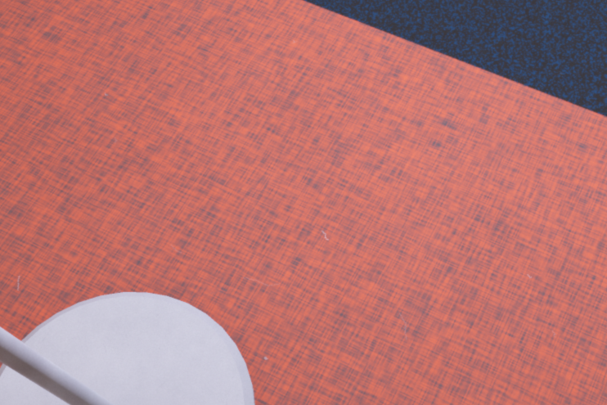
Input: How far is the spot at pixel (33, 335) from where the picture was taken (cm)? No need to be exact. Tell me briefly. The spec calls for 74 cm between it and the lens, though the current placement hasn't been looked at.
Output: Around 59 cm.
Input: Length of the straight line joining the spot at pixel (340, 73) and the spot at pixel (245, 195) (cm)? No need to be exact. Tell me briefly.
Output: About 11 cm.
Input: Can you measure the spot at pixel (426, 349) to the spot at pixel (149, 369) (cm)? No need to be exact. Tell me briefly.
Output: Around 15 cm.
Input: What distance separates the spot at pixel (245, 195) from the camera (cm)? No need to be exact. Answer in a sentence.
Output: The depth is 65 cm.
